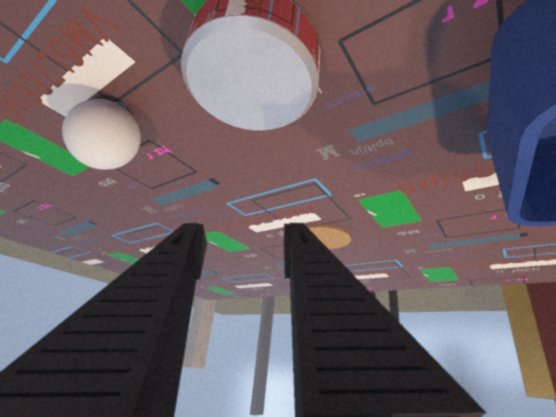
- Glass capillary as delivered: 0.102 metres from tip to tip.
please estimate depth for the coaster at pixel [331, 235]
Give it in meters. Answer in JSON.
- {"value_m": 0.467}
